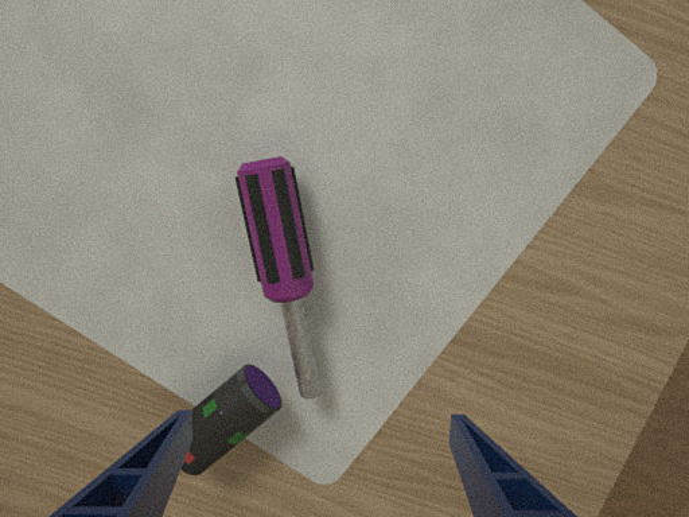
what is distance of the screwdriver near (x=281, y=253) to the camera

About 22.4 cm.

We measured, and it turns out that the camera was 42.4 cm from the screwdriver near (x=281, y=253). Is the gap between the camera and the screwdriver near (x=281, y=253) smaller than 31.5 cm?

No.

